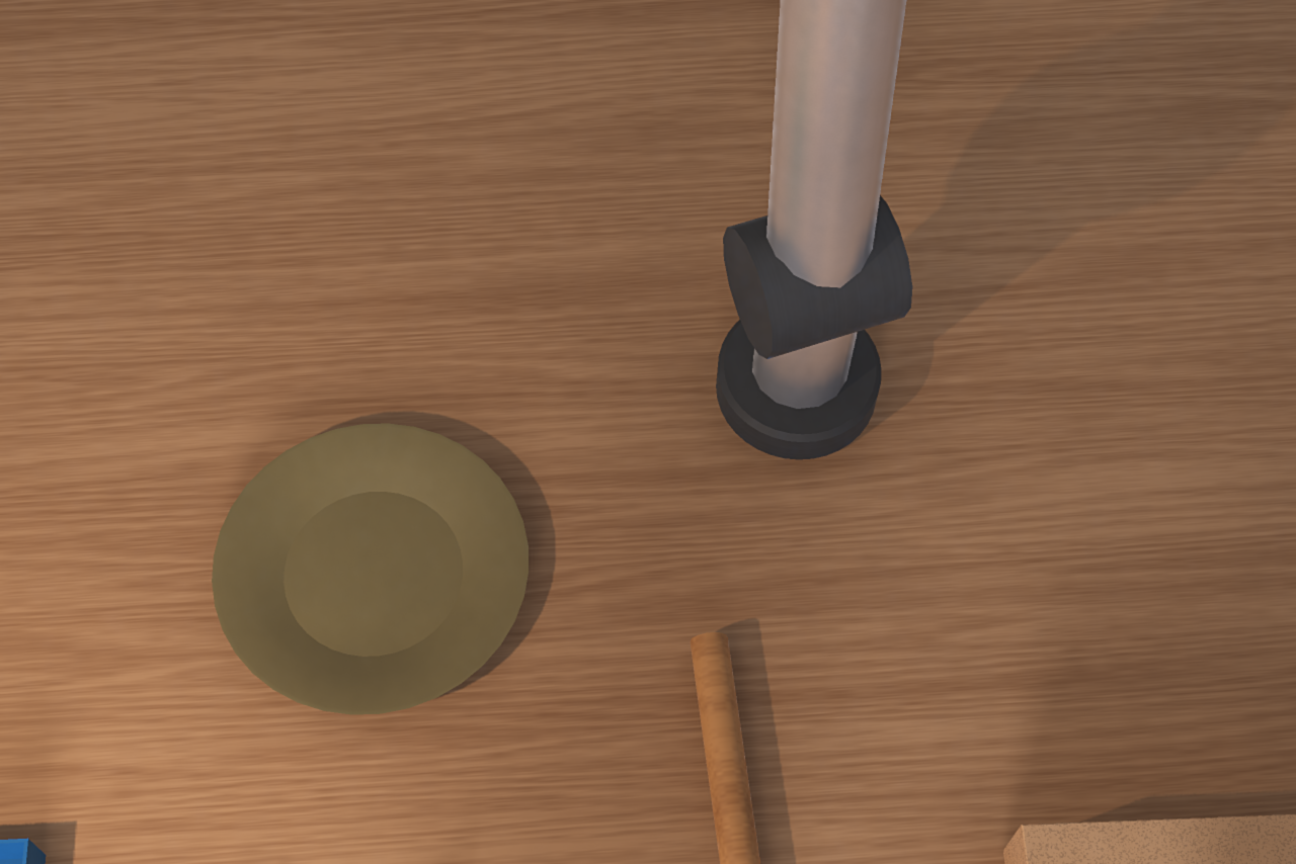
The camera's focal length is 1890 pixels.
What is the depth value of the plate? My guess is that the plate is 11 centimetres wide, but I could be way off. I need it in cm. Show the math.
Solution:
Actual size ~ 20.8 cm
Opposite edges: (213, 569), (528, 569)
Size in pixels = 528 - 213 = 315 px
Depth = focal length * actual size / size in pixels = 1890 * 20.8 / 315 = 124.8 cm
